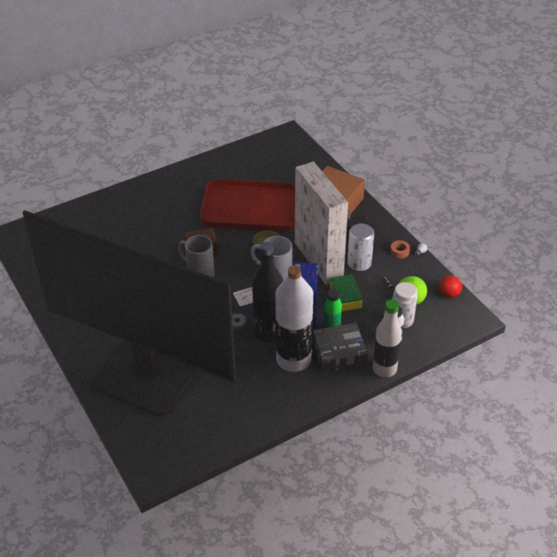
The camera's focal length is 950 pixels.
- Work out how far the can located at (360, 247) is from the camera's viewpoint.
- approx. 252 cm
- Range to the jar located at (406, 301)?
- approx. 237 cm
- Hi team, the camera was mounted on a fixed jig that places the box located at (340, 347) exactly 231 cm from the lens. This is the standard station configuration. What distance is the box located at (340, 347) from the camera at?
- 231 cm
